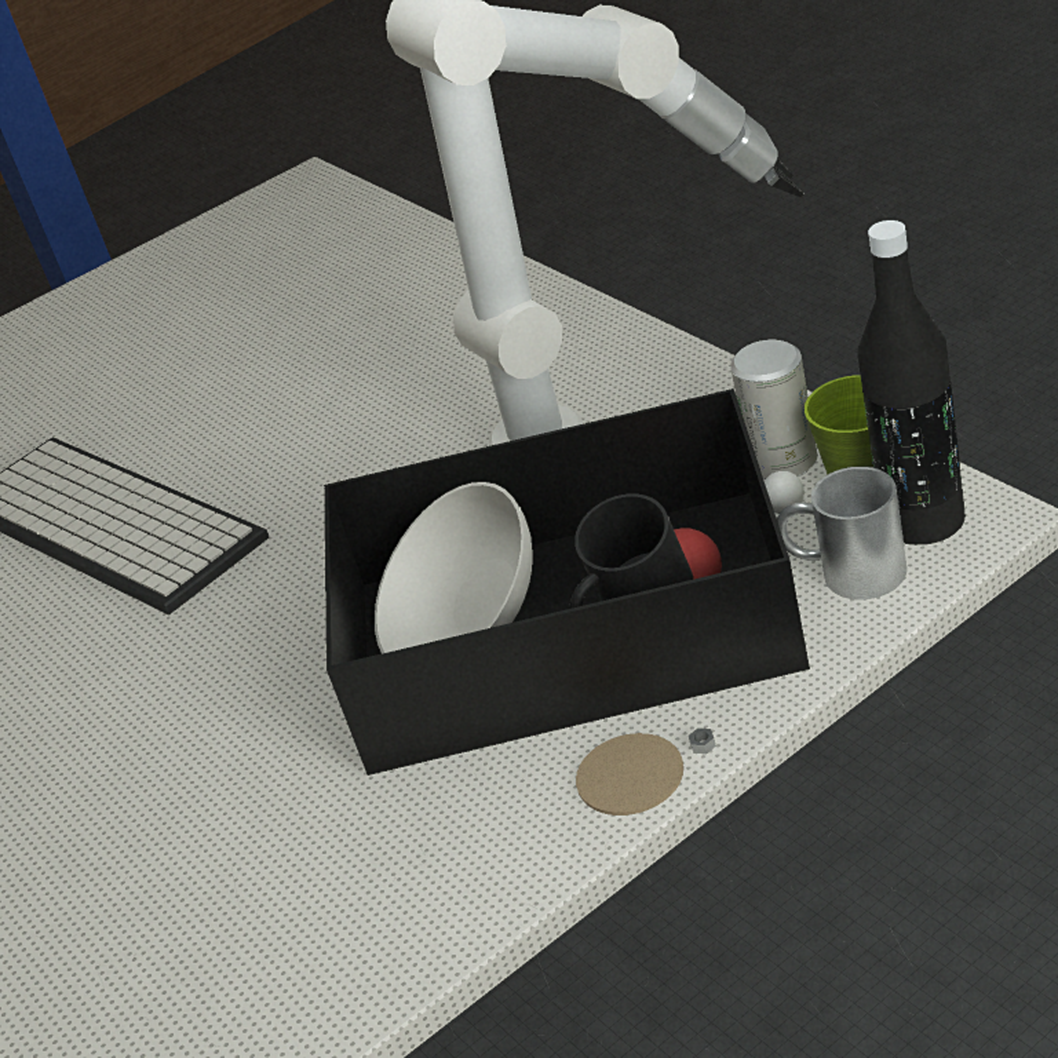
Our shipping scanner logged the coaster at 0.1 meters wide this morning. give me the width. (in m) 0.1 meters wide.
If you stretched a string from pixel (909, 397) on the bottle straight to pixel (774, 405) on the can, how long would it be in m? 0.2 meters
